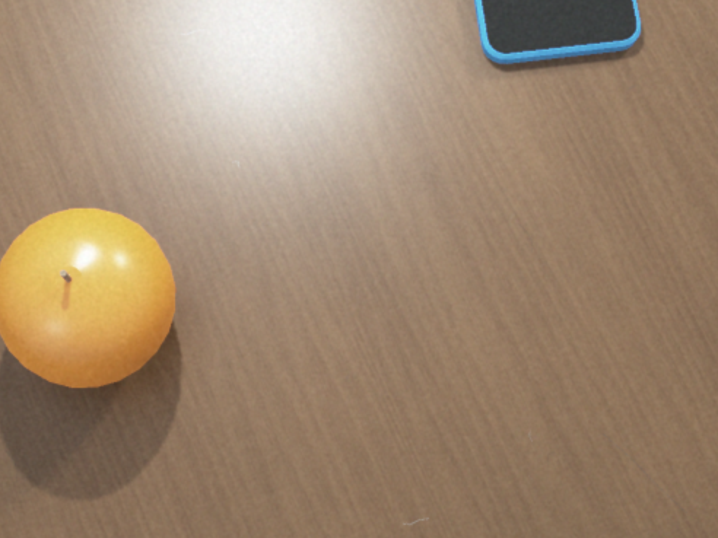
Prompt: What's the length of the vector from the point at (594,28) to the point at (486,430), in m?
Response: 0.181

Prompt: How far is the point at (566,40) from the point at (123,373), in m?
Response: 0.238

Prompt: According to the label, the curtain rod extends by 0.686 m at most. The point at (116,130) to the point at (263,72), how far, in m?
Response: 0.069

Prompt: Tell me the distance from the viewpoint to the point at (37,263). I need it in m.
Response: 0.477

